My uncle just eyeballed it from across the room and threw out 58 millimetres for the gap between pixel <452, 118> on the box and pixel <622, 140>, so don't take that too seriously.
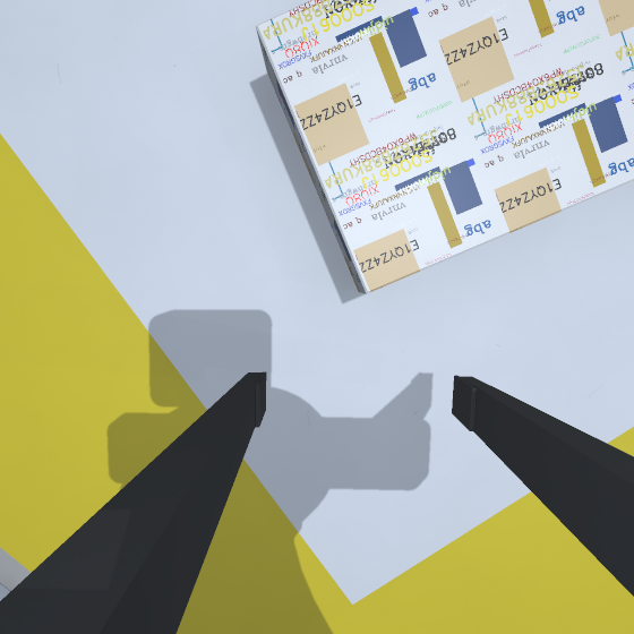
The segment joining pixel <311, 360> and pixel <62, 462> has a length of 141 millimetres.
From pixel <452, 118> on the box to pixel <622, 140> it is 66 millimetres.
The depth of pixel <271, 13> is 168 millimetres.
